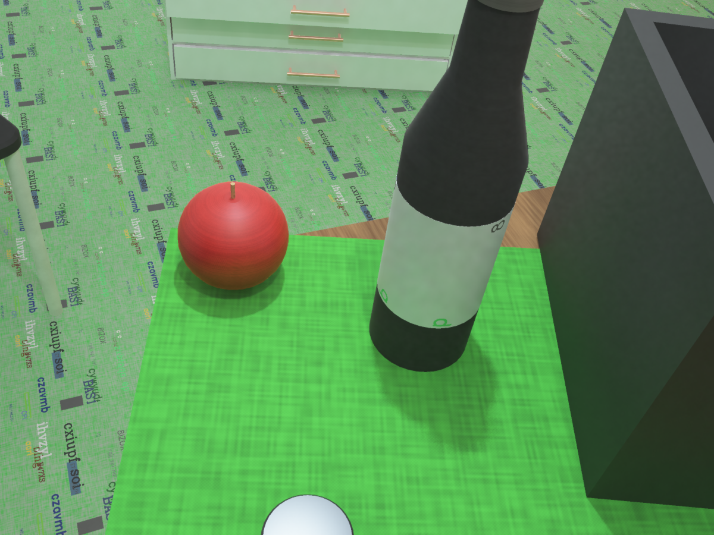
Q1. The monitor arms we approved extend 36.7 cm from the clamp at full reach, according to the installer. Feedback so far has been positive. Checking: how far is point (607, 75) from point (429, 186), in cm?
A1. 15.2 cm

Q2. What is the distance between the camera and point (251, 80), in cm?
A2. 225.2 cm

